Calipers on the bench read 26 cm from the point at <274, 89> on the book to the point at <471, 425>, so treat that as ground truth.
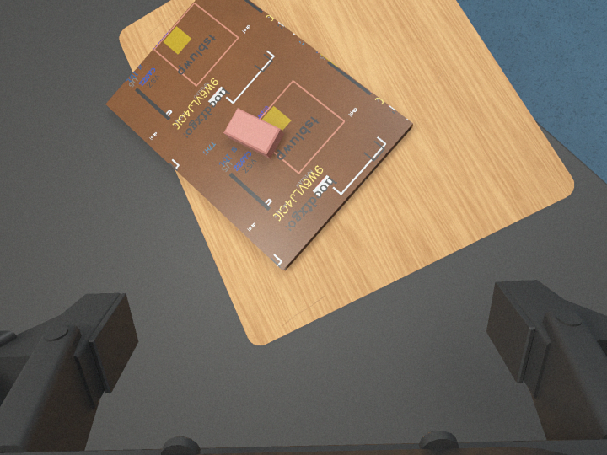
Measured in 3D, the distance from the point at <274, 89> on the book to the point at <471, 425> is 26 cm.
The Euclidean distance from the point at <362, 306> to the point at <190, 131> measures 17.9 cm.
